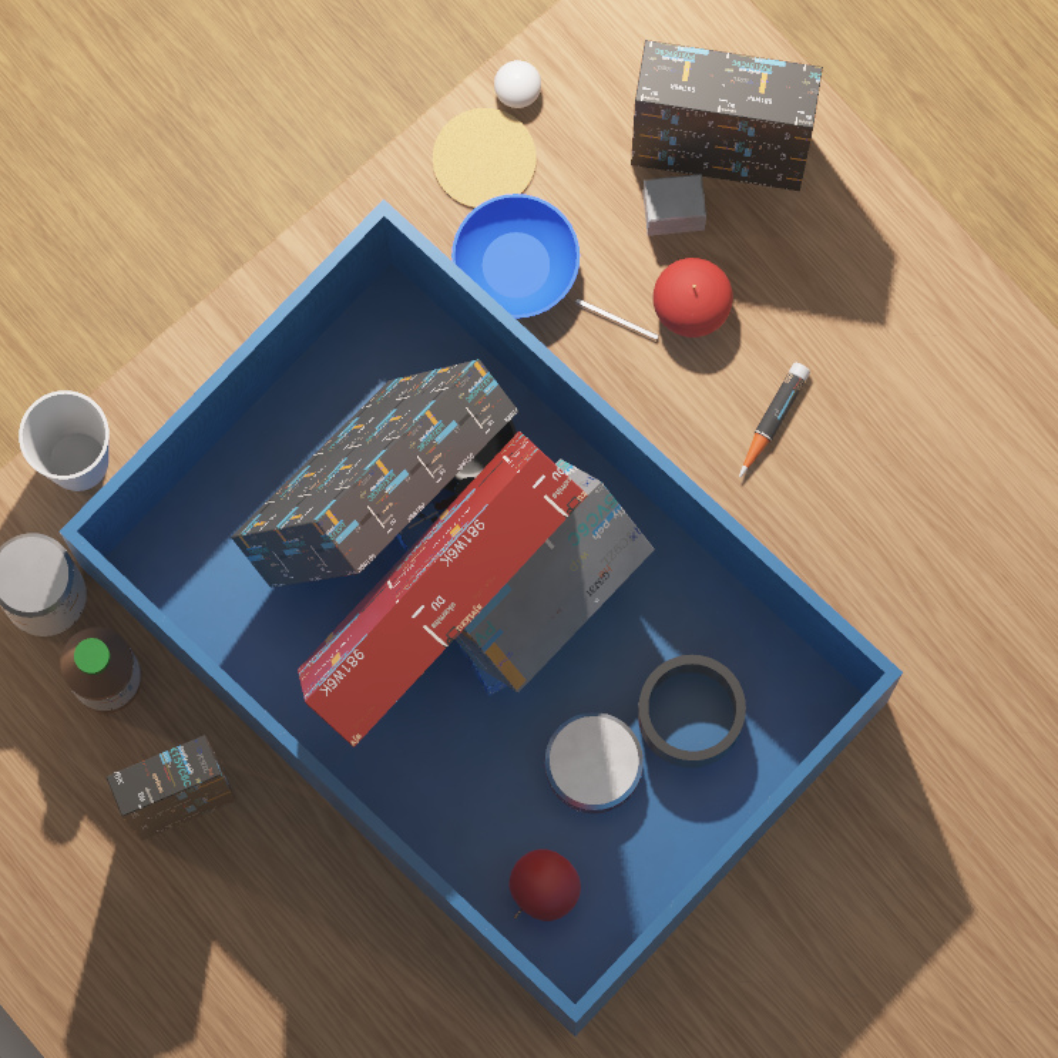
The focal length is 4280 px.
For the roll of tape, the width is 9 centimeters.
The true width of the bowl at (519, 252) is 11 centimeters.
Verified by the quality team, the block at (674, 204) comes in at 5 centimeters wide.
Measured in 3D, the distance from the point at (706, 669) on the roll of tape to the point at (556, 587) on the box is 17 centimeters.
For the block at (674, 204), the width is 5 centimeters.
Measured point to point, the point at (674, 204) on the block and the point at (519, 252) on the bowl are 14 centimeters apart.
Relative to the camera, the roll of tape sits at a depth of 360 centimeters.
